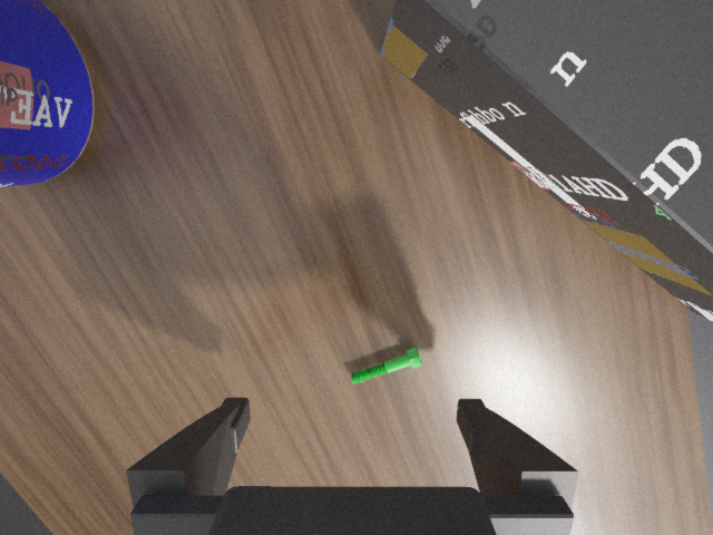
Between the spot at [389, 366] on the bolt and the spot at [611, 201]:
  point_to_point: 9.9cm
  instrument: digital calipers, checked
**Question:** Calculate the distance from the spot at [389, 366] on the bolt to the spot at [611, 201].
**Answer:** 9.9cm

